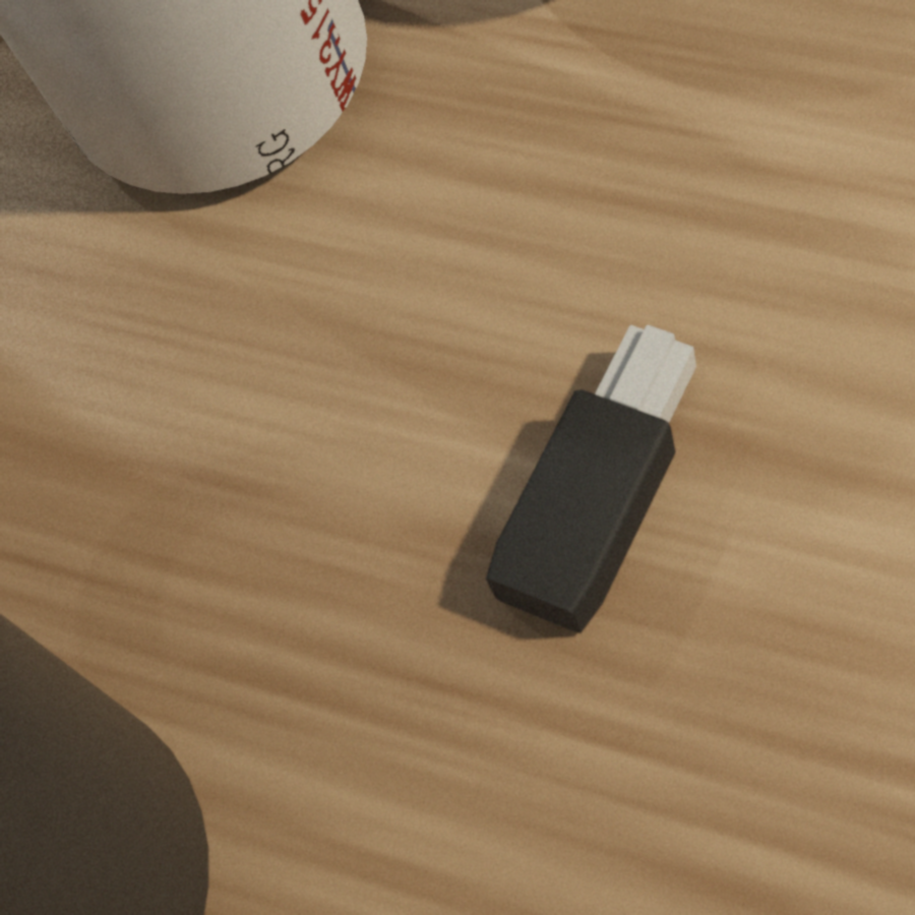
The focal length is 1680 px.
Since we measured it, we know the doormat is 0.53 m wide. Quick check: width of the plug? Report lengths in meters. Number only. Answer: 0.019
